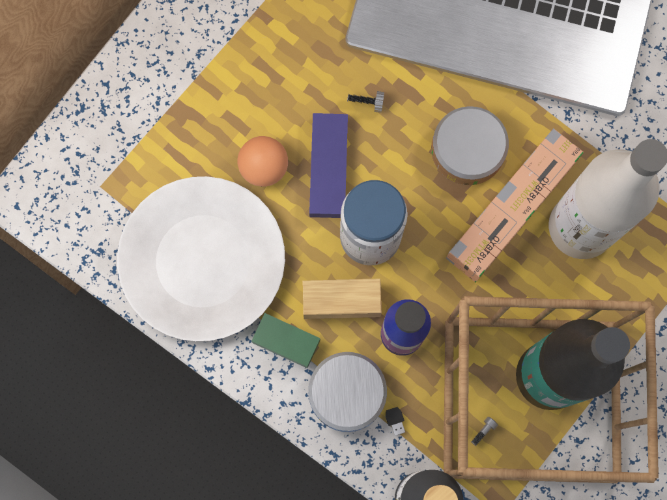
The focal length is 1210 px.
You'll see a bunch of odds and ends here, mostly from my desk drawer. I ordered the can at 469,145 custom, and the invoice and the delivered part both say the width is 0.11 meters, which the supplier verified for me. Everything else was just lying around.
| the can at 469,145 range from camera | 1.77 meters |
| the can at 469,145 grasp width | 0.11 meters |
